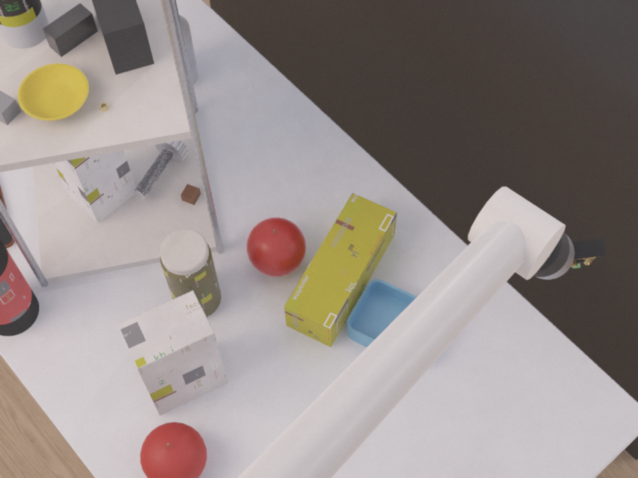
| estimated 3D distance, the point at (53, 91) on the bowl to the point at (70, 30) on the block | 80 millimetres |
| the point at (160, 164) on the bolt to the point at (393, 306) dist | 398 millimetres |
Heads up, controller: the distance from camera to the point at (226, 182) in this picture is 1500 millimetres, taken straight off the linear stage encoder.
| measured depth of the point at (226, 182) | 1500 millimetres |
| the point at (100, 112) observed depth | 1193 millimetres |
